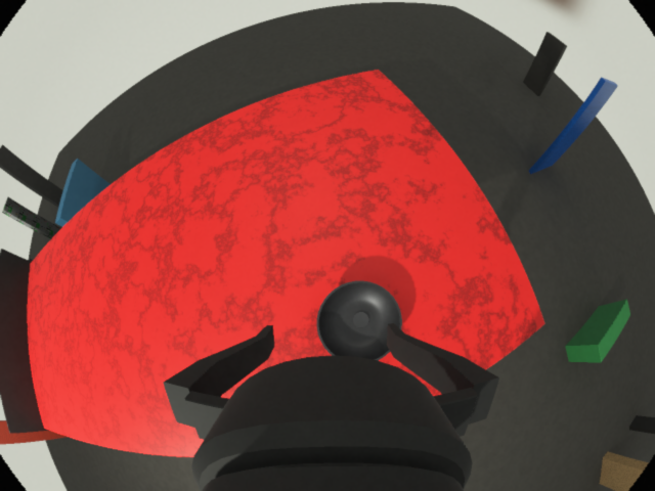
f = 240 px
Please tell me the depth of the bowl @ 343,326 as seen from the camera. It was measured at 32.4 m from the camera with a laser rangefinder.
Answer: It looks closer to 32.4 cm, so I'd double-check that 32.4 m.
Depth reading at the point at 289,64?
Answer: 194.7 cm
